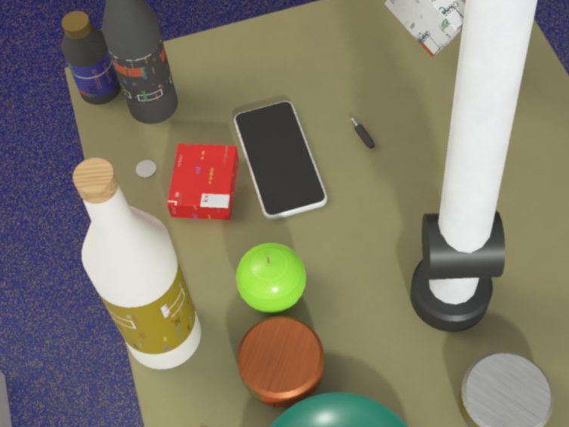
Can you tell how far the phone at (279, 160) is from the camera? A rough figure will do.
100cm

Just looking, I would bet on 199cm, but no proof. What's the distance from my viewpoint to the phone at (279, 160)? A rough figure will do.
100cm

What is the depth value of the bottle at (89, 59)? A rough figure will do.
99cm

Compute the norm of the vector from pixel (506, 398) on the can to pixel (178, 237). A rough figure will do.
38cm

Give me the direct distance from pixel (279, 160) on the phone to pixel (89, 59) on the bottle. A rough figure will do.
24cm

